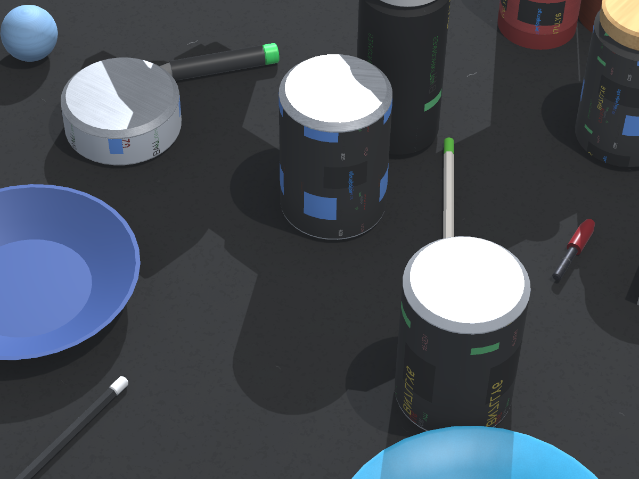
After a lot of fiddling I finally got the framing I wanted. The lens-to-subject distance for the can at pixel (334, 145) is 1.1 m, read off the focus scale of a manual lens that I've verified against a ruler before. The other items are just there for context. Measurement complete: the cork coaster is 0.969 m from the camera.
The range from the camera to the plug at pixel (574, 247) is 1.165 m.
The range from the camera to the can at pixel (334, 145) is 1.1 m.
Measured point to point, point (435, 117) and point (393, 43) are 0.099 m apart.
